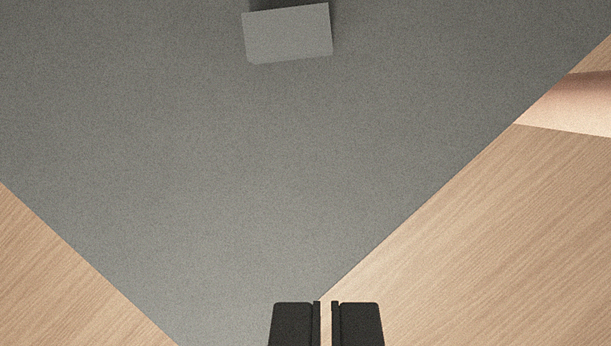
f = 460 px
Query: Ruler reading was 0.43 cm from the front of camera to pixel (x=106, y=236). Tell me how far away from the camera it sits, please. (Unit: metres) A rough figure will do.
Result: It looks closer to 0.43 metres, so I'd double-check that 0.43 cm.
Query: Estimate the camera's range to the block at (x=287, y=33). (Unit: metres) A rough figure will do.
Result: 0.35 metres
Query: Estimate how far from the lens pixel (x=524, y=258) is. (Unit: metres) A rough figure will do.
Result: 1.06 metres
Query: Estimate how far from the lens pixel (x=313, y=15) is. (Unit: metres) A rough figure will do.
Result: 0.35 metres
